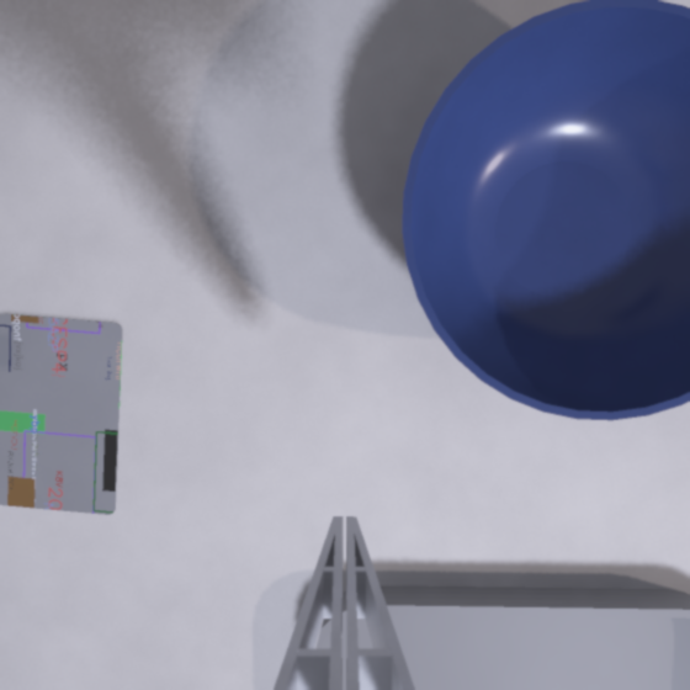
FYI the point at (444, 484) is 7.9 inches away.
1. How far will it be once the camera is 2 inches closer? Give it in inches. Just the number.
5.9
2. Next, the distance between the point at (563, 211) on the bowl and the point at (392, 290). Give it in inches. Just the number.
2.4
